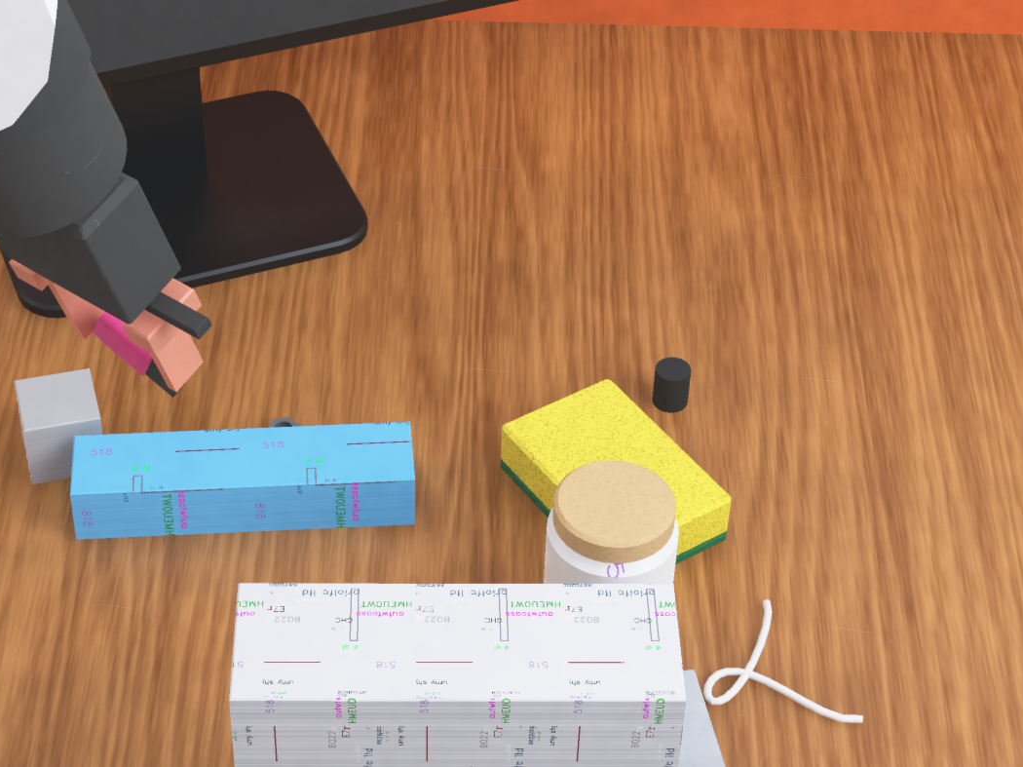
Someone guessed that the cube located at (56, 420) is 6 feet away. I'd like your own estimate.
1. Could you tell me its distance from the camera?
around 4 feet
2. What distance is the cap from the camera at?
around 4 feet
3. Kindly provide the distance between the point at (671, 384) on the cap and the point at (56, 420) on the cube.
around 1 foot
